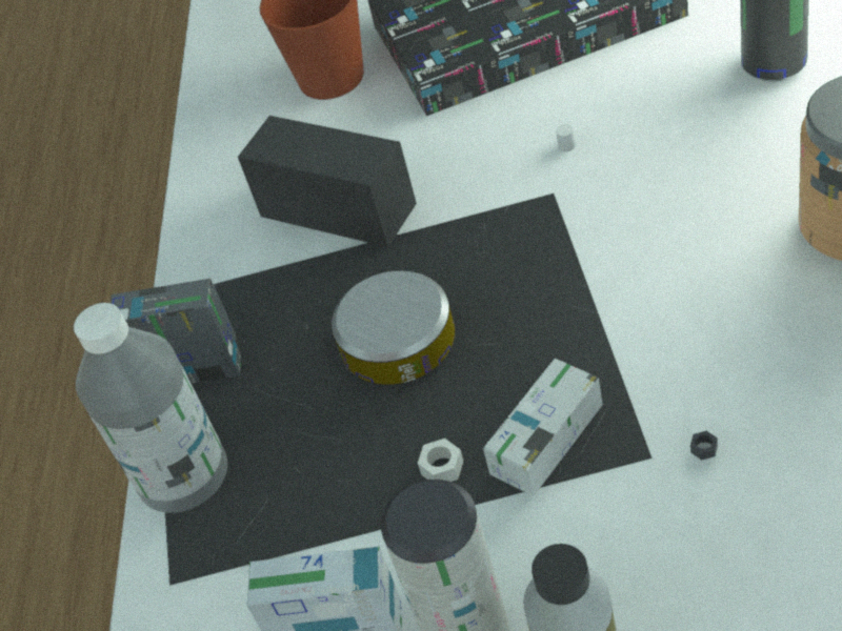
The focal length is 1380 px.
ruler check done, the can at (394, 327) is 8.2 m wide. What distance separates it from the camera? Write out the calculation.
8.2 m can't be right, so I'll go by the picture.
True size ~ 8.2 cm
Edge pixels: (337, 344), (449, 312)
Size in the image = sqrt((449 - 337)**2 + (344 - 312)**2) = 116 px
Depth = focal length * true size / size in the image = 1380 * 8.2 / 116 = 97.6 cm
